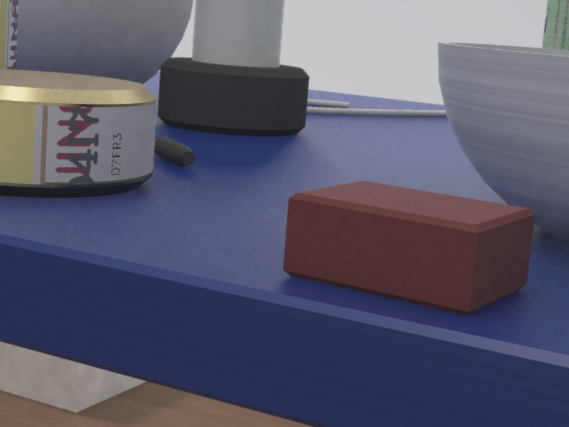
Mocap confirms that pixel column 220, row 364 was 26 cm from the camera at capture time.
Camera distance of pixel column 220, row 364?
Based on your figure, 26 cm.

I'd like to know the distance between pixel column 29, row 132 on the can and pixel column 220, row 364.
It comes to 12 cm.

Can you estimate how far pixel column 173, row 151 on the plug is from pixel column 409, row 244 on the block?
I get 20 cm.

